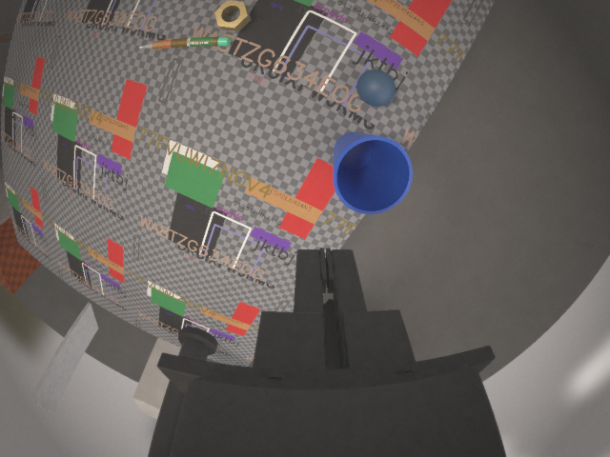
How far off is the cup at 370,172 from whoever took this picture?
about 24.9 cm
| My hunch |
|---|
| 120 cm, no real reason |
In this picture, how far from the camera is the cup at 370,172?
about 24.9 cm
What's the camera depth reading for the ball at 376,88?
about 19.1 cm
